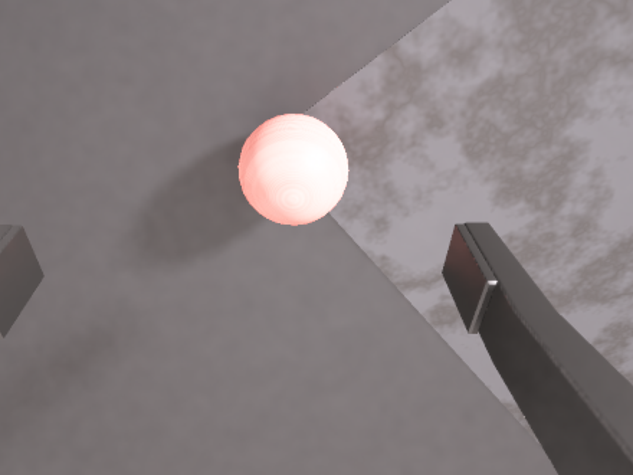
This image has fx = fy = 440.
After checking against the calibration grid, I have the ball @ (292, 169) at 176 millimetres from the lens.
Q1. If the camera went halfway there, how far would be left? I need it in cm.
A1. That comes to 8.8cm.

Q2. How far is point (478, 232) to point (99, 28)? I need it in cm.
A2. 17.4cm

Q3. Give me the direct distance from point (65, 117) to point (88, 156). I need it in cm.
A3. It comes to 2.1cm.

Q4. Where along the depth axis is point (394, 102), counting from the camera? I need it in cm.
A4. It's 20.9cm away.

